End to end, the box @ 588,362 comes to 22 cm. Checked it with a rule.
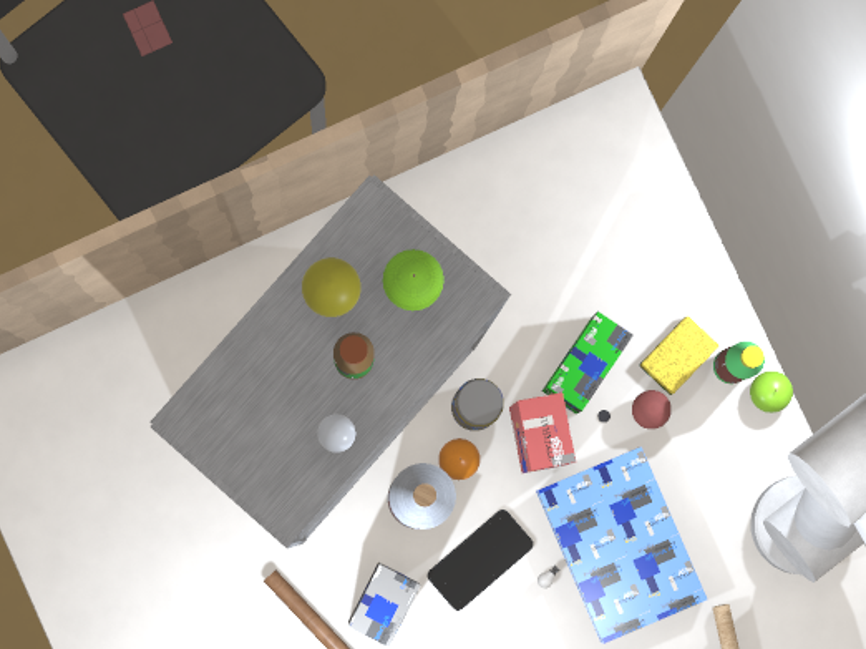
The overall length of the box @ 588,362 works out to 22 cm.
